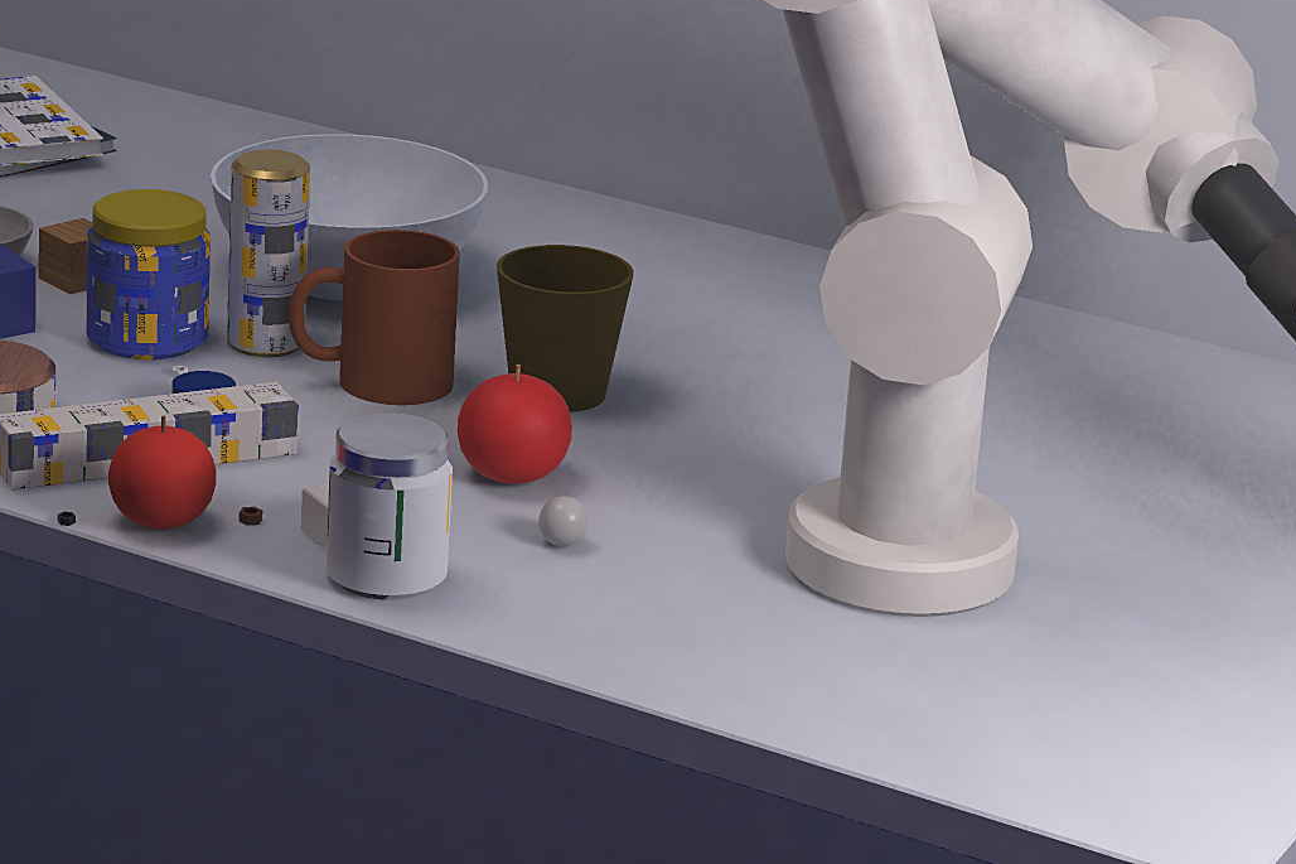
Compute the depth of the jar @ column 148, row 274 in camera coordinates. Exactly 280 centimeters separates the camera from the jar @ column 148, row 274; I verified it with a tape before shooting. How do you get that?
Depth = 280.0 cm, as given
There's nothing to calculate: the depth is 280.0 cm.
